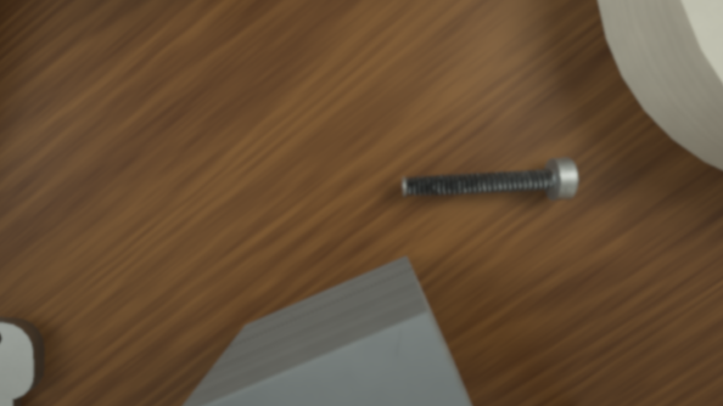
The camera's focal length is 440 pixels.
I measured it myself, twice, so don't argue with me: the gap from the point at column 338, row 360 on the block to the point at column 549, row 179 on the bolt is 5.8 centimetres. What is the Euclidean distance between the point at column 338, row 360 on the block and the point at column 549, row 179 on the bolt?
From what you told me, 5.8 centimetres.
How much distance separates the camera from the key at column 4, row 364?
10.1 centimetres.
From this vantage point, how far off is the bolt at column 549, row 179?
Depth: 9.1 centimetres.
